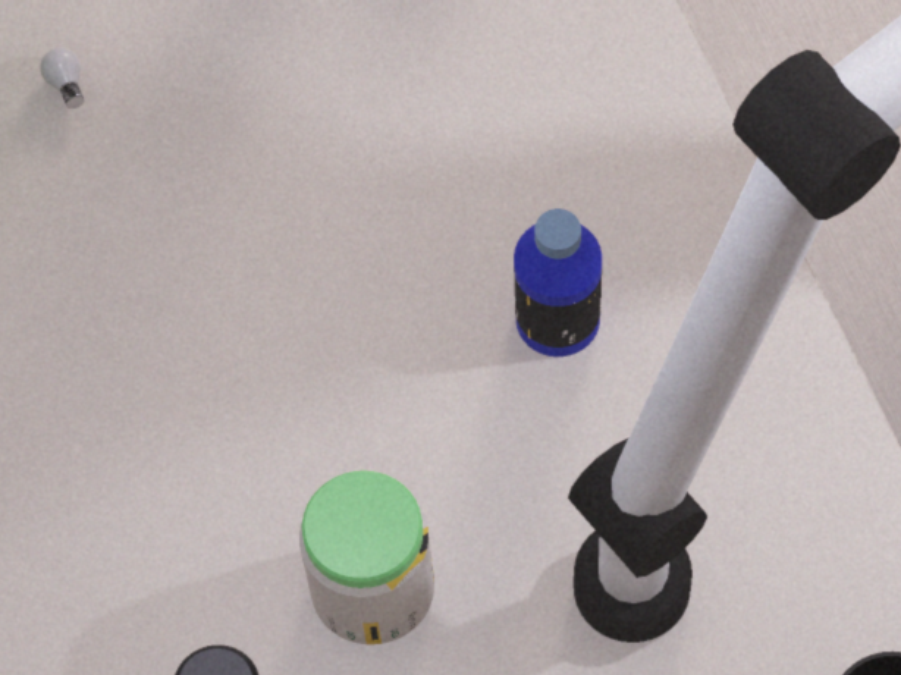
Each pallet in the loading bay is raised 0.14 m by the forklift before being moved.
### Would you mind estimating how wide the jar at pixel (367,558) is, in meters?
0.08

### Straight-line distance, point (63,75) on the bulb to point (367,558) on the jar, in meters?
0.47

